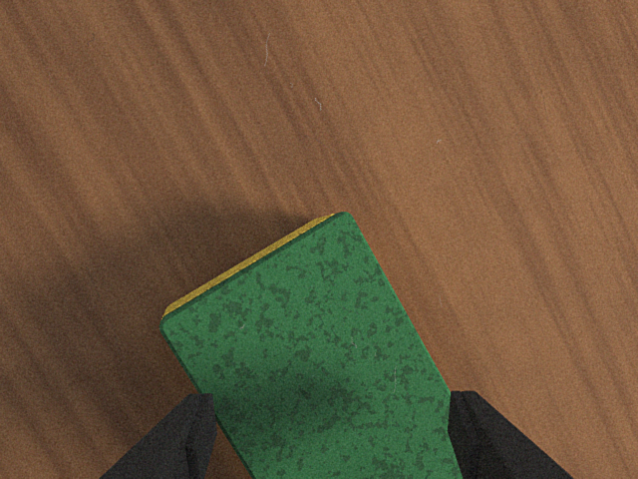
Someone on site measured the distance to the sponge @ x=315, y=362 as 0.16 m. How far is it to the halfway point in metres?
0.08
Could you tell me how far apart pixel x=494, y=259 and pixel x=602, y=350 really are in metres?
0.075
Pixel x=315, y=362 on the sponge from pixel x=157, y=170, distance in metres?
0.095
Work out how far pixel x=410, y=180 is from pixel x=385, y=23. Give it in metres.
0.069
